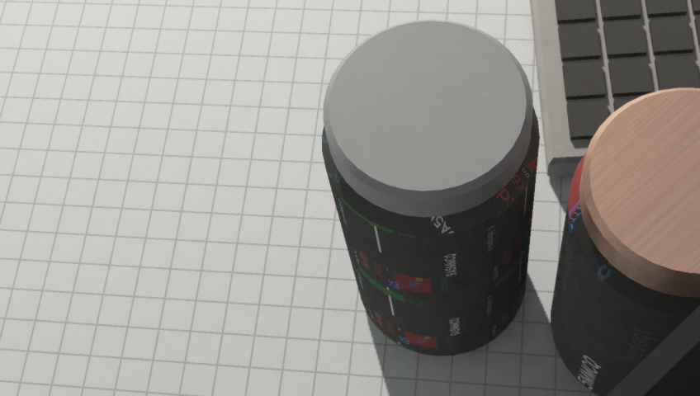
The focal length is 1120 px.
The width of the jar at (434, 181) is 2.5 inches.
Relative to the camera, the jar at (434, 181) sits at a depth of 12.4 inches.
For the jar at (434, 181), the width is 2.5 inches.
